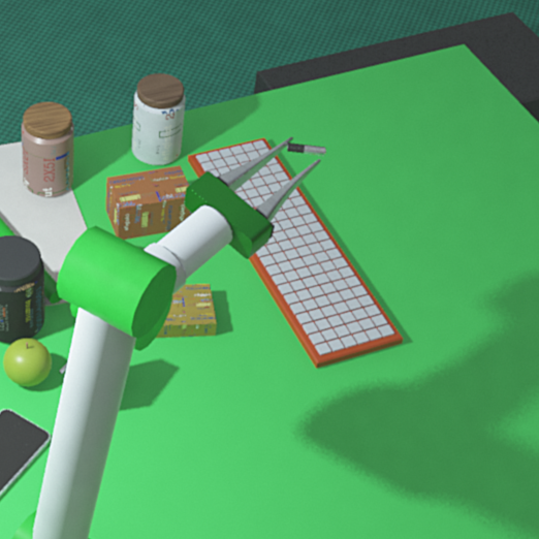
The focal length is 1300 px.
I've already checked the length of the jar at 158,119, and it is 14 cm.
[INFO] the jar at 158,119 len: 14 cm
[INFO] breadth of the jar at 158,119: 7 cm
